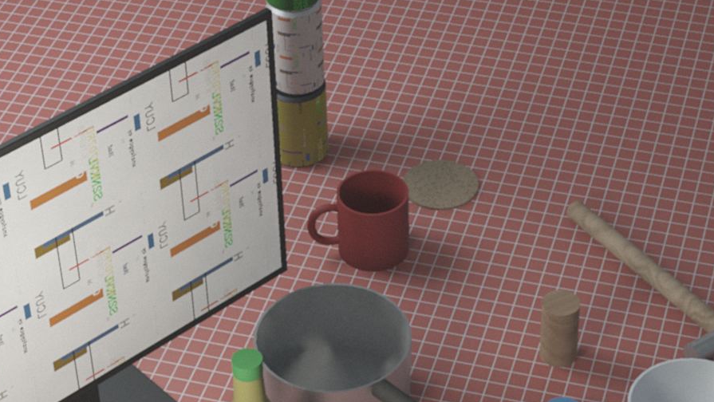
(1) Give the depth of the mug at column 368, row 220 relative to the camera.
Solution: ~2.31 meters
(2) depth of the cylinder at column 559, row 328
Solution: ~2.19 meters
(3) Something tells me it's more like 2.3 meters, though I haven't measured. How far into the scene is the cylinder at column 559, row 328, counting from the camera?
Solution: ~2.19 meters
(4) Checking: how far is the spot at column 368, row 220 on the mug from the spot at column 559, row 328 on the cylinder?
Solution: ~0.27 meters
